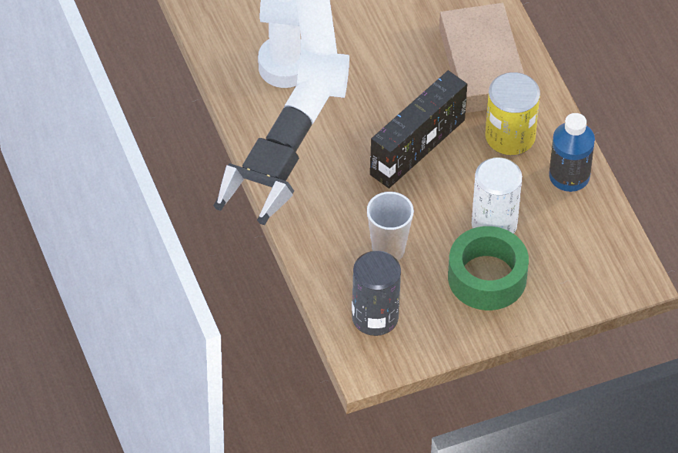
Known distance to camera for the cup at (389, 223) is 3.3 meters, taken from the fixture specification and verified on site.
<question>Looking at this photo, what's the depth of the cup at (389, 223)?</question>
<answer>3.3 meters.</answer>
